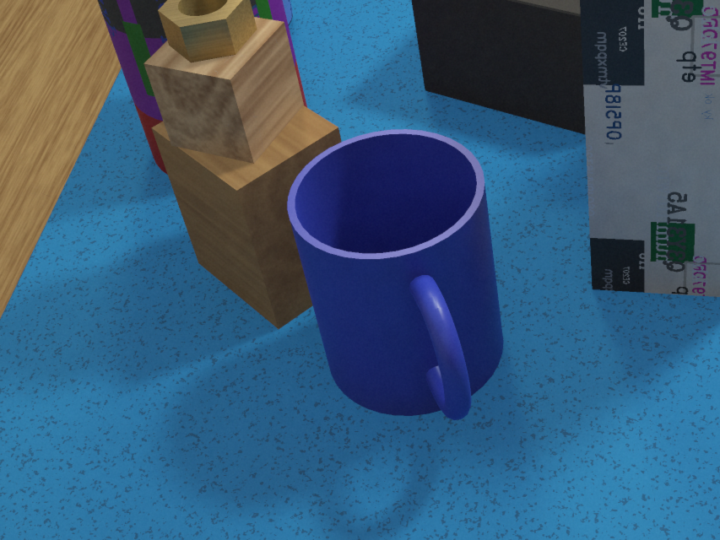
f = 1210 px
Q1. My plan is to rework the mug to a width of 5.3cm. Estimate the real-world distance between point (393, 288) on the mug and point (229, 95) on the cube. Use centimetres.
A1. 10.5cm

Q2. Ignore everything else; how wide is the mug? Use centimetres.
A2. 7.4cm

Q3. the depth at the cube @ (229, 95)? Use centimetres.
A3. 48.3cm

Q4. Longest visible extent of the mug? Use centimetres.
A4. 11.7cm

